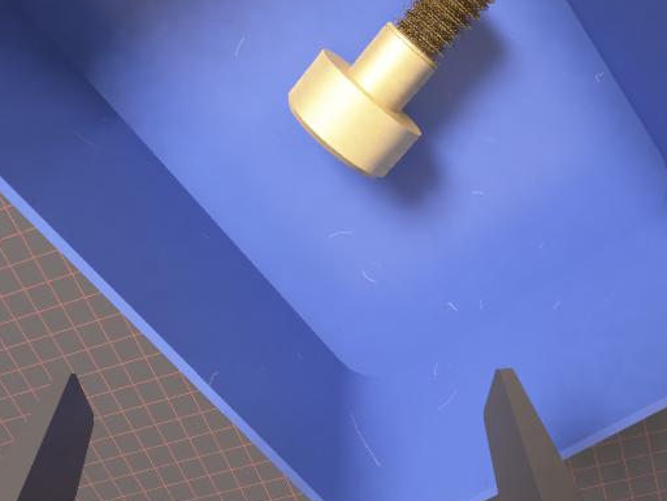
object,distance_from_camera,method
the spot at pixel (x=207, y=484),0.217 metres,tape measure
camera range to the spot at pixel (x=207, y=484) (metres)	0.217
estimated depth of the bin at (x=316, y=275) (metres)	0.18
